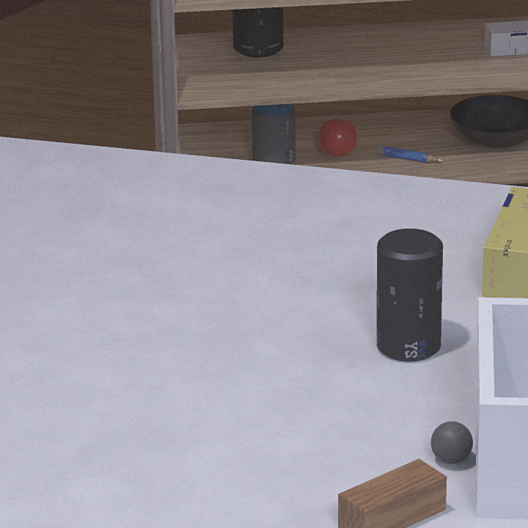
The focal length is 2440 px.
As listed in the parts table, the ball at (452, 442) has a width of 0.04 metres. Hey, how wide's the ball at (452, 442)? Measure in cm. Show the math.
Actual span ≈ 4.0 cm, as given
So the width is 4.0 cm.
